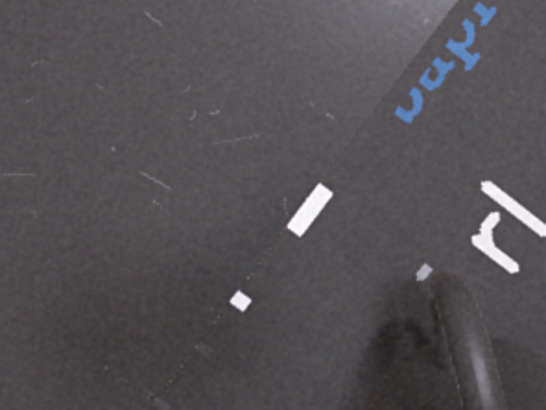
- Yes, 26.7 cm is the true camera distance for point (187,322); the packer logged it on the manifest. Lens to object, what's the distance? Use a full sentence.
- In camera coordinates, point (187,322) has a depth of 26.7 cm.
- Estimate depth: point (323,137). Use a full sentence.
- The camera sees point (323,137) at a depth of 25.4 cm.
